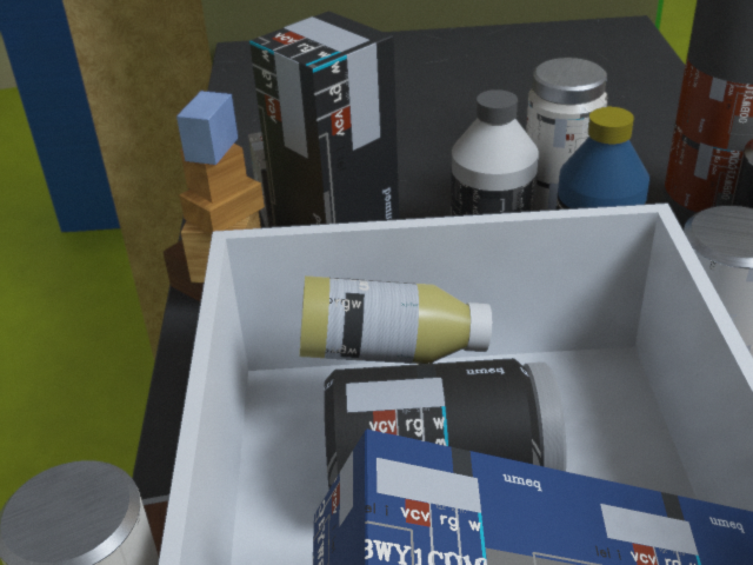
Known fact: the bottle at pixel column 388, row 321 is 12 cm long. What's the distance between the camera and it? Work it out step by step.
Physical span = 12.0 cm (as stated)
Endpoints: (301, 316), (490, 328)
Span in the image = √((490 − 301)² + (328 − 316)²) = 189 px
Focal length ≈ 920 px
Depth = focal length × physical span ÷ span in the image = 920 × 12.0 ÷ 189 = 58.4 cm
